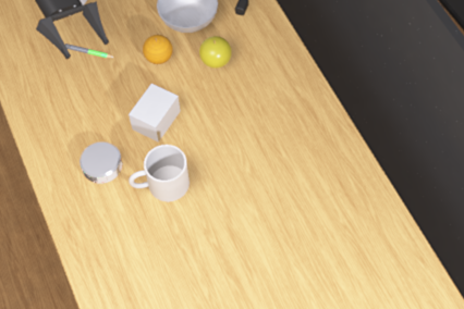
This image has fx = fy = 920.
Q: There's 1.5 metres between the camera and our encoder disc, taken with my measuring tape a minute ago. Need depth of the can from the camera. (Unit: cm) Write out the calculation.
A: True span ~ 8.2 cm
Edges: (82, 168), (120, 156)
Span in pixels = sqrt((120 - 82)**2 + (168 - 156)**2) = 40 px
Depth = focal length * true span / span in pixels = 920 * 8.2 / 40 = 188.6 cm
